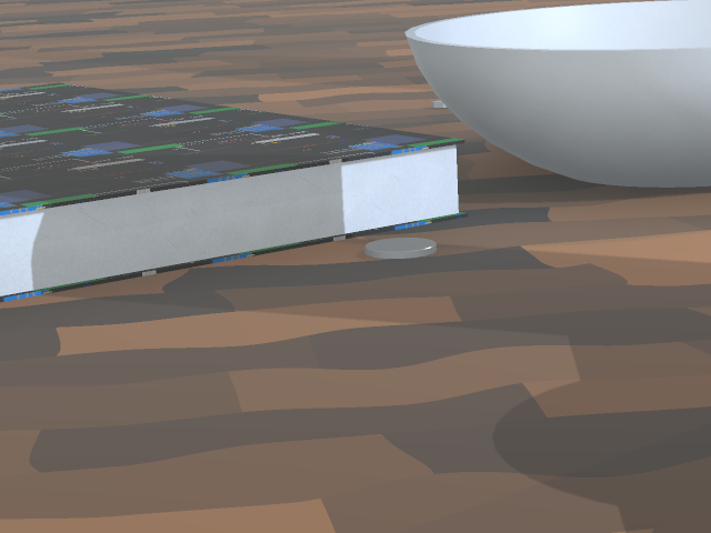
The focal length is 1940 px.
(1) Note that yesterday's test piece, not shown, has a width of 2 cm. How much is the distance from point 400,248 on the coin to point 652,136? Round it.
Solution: Roughly 9 cm.
